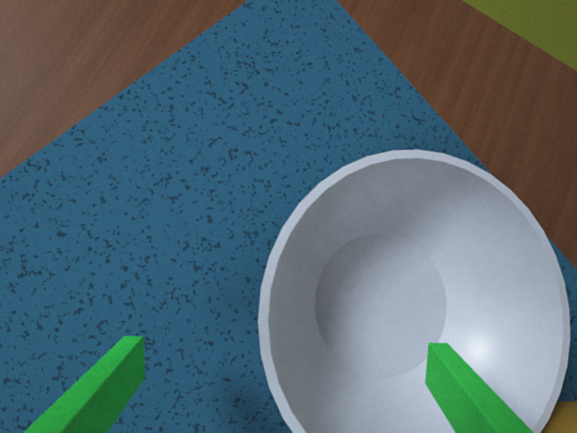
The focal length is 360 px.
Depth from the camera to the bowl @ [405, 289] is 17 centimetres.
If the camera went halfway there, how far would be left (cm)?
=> 8.5
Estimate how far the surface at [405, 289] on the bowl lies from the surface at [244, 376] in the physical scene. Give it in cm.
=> 8.4
